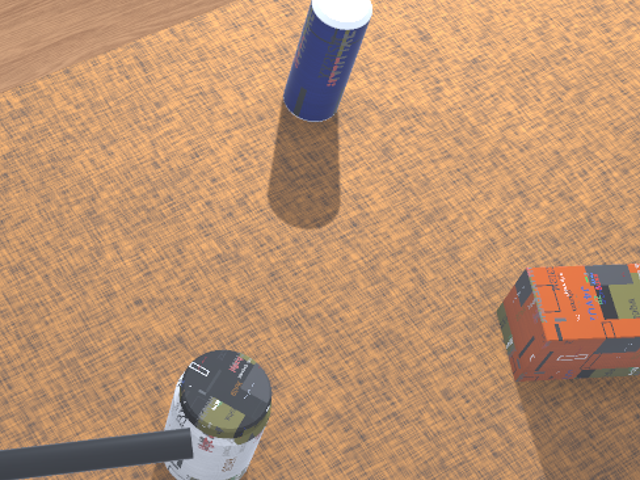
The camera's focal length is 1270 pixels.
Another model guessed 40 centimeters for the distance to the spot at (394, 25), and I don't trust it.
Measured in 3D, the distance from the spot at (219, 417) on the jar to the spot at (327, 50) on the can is 37.6 centimeters.
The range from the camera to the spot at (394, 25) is 129.3 centimeters.
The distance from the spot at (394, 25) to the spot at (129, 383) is 48.5 centimeters.
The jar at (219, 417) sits 89.2 centimeters from the camera.
